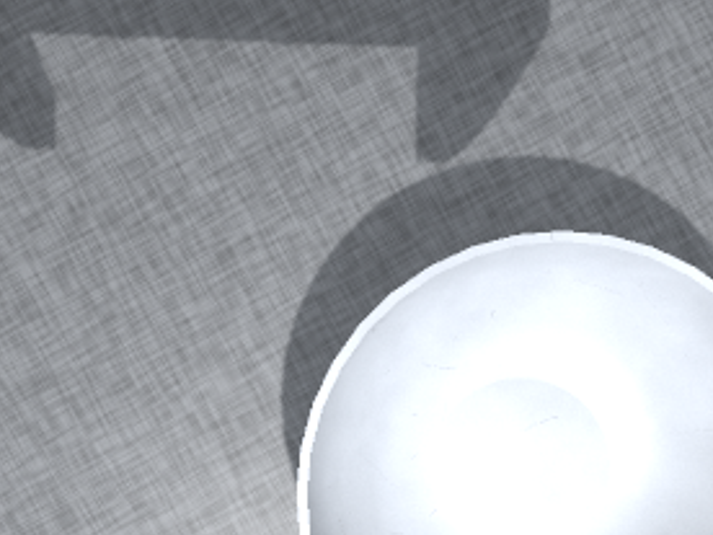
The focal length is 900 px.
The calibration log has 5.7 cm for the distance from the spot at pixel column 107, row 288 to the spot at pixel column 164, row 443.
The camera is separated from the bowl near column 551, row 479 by 30.9 cm.
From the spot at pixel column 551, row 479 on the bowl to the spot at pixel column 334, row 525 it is 8 cm.
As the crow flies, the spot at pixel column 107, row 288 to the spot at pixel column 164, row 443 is 5.7 cm.
